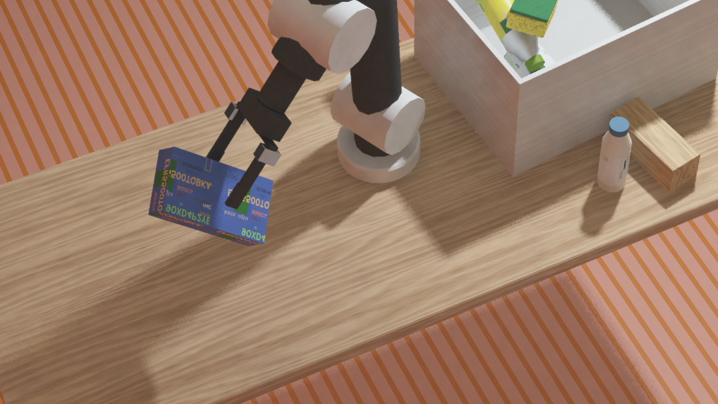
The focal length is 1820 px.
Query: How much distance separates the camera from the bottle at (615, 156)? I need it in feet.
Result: ~9.1 ft
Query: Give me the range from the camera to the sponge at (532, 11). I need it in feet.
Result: ~9.3 ft
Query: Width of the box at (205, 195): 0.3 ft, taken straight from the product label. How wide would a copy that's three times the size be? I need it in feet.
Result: 0.9 ft
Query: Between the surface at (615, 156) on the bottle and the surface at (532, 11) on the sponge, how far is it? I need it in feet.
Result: ~0.8 ft
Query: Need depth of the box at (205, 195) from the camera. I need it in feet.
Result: ~7.5 ft
